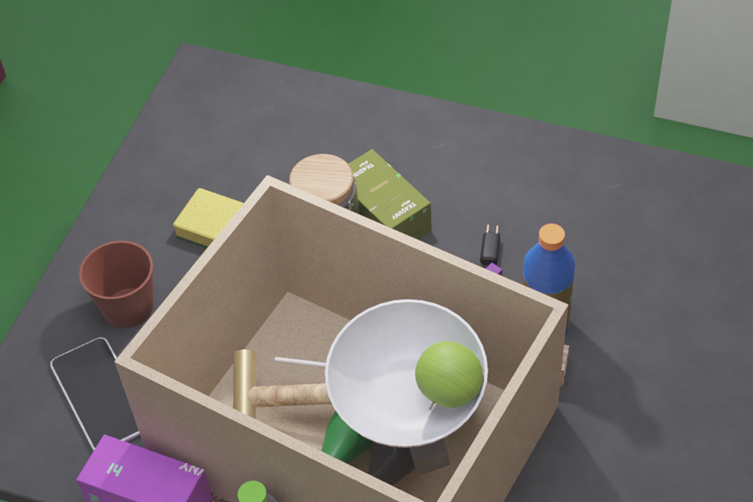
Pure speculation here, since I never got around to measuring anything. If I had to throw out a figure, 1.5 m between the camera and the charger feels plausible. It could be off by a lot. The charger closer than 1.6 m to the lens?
no
